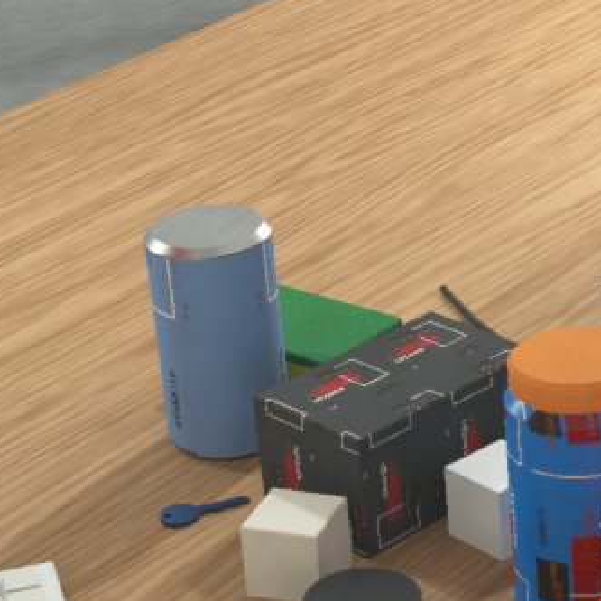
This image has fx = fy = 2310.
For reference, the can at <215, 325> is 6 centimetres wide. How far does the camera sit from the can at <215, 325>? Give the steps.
Actual size = 6.0 cm (from the question)
Edges: (158, 339), (280, 325)
Size in pixels = √((280 − 158)² + (339 − 325)²) = 123 px
Depth = focal length × actual size / size in pixels = 2310 × 6.0 / 123 = 112.7 cm
